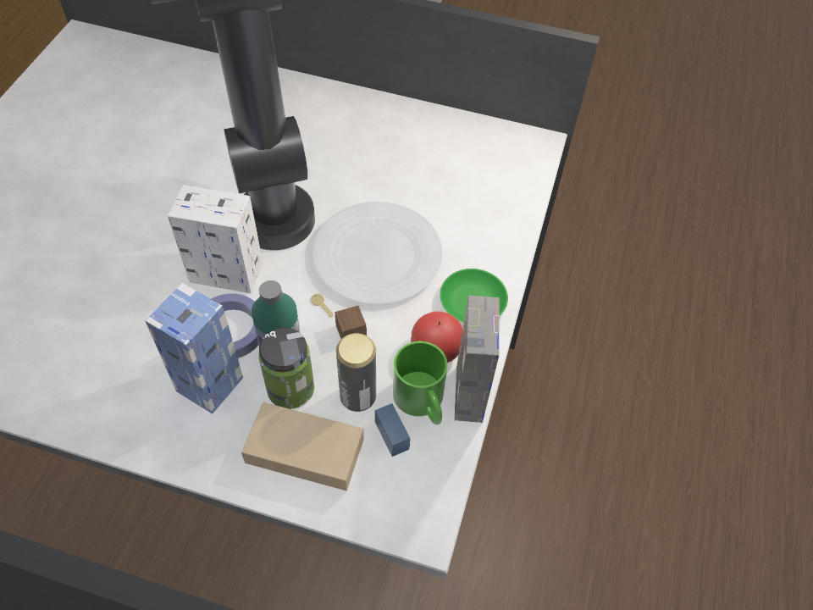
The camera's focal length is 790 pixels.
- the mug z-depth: 117cm
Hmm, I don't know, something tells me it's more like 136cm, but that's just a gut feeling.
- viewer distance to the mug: 117cm
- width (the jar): 7cm
